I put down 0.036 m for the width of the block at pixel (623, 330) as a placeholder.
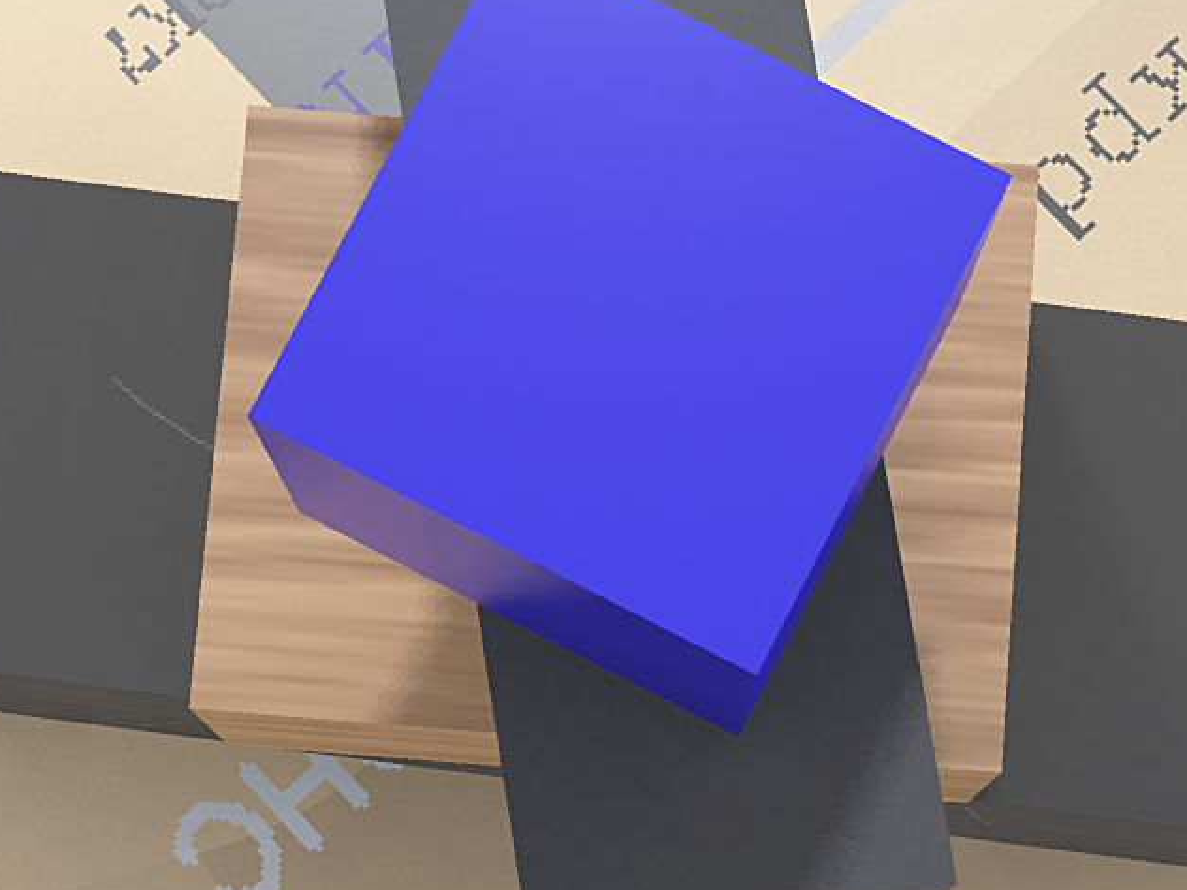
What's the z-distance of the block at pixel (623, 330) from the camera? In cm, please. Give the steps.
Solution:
Real size ≈ 3.4 cm
Endpoints: (366, 196), (878, 458)
Size in pixels = √((878 − 366)² + (458 − 196)²) = 575 px
Focal length ≈ 3510 px
Depth = focal length × real size / size in pixels = 3510 × 3.4 / 575 = 20.8 cm
